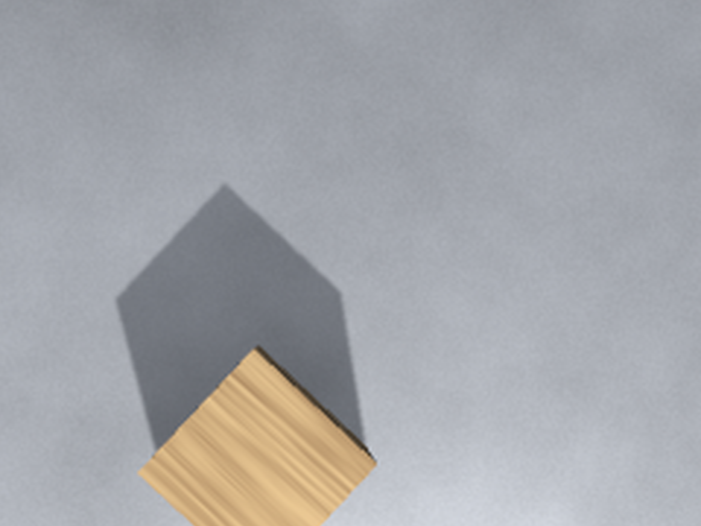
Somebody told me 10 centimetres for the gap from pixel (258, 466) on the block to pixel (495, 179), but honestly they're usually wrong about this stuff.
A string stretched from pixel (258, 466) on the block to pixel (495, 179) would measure 8.1 centimetres.
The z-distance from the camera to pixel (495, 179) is 25 centimetres.
